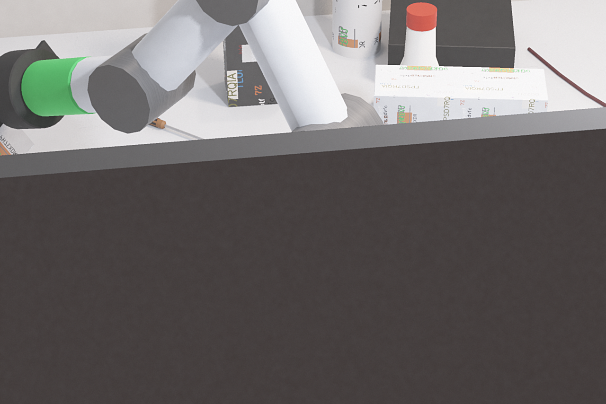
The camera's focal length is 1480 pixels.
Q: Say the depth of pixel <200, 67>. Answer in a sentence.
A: Pixel <200, 67> has a depth from the camera of 1854 millimetres.
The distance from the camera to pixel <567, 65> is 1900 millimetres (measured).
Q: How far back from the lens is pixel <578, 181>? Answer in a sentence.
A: The distance from the camera to pixel <578, 181> is 754 millimetres.
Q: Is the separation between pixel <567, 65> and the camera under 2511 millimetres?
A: yes
